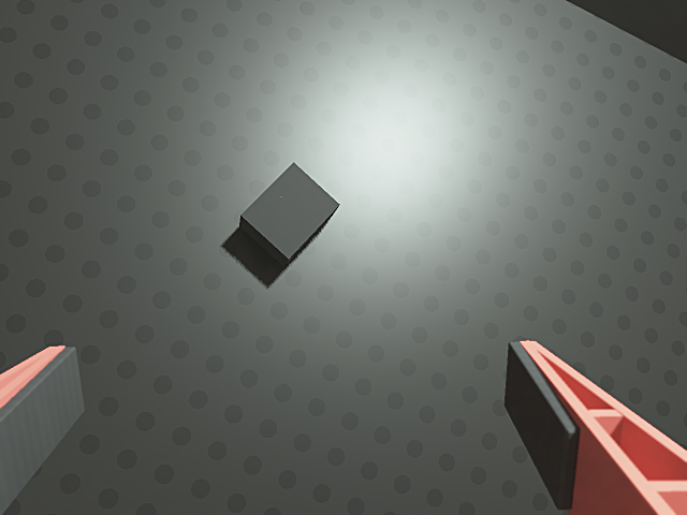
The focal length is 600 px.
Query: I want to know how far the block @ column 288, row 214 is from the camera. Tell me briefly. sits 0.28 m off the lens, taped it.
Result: 0.28 m, going by the figure you gave.
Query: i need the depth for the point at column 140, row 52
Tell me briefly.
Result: That's 0.302 m.
